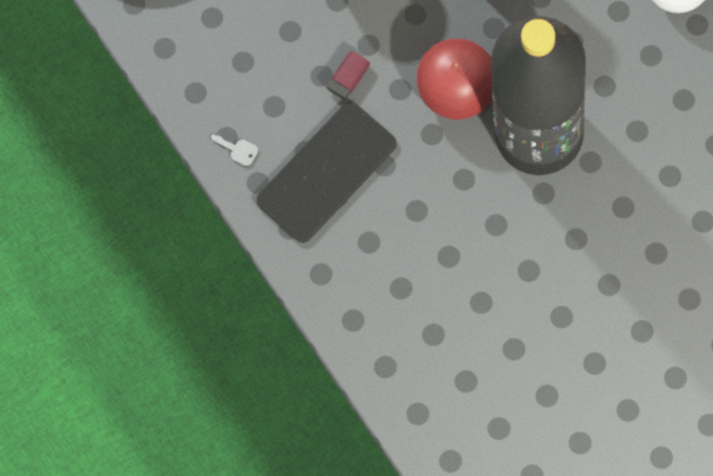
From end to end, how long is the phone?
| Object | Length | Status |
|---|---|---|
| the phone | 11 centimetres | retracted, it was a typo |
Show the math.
Distance: about 369.1 cm
Endpoints: (277, 223), (375, 120)
Span in pixels = sqrt((375 - 277)^2 + (223 - 120)^2) = 142 px
Focal length: about 3760 px
Actual span = distance * span in pixels / focal length = 369.1 * 142 / 3760 = 13.9 cm
